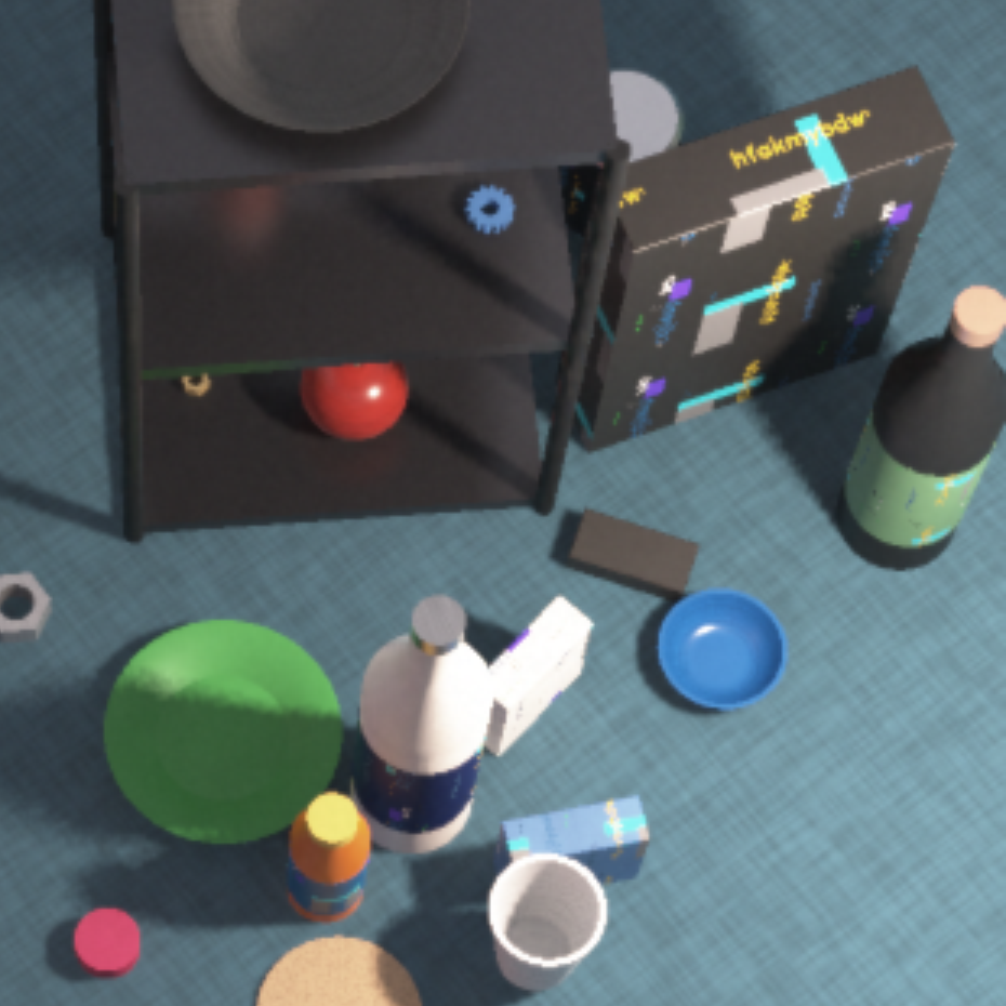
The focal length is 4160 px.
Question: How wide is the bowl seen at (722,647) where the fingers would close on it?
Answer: The bowl seen at (722,647): about 0.08 m.

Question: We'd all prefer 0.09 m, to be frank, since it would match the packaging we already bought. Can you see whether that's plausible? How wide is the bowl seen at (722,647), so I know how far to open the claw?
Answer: About 0.08 m across.

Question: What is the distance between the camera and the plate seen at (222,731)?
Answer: Its depth is about 2.62 m.

